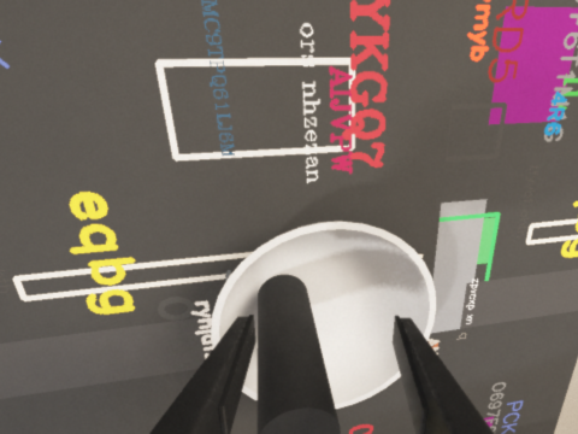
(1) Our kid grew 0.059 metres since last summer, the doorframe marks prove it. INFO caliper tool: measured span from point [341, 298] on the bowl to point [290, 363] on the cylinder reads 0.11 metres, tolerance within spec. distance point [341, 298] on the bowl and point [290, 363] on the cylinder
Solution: 0.11 metres
